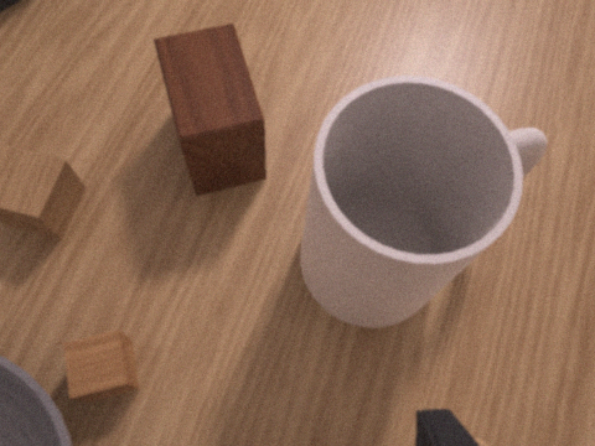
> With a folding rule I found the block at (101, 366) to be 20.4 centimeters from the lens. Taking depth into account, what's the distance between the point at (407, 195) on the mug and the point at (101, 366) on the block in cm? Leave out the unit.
13.9
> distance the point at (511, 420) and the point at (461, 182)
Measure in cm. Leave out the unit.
10
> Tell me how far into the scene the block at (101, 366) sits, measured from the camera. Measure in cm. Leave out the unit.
20.4
